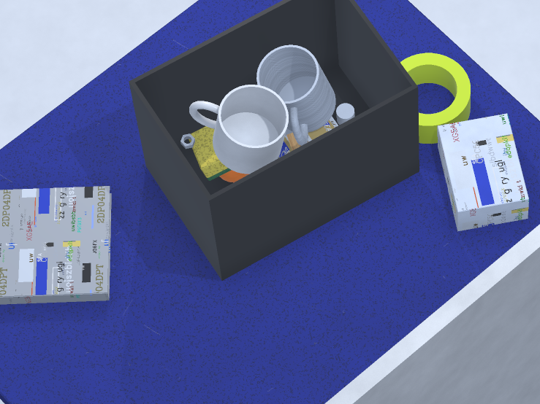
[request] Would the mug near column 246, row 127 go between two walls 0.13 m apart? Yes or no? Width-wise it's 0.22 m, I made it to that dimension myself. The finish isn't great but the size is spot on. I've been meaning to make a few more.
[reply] No.
